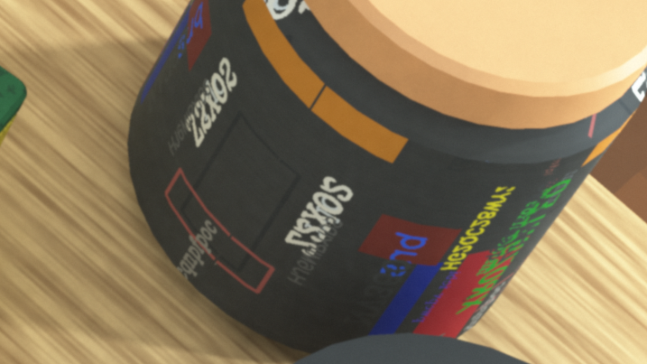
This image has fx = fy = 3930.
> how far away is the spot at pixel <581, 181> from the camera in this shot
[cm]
81 centimeters.
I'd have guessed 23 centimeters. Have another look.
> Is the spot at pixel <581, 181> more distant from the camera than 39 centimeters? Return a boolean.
True
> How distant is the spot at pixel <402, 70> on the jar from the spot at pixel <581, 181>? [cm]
6 centimeters.
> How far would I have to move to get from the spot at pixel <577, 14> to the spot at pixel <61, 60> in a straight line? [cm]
13 centimeters.
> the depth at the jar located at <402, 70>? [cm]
76 centimeters.
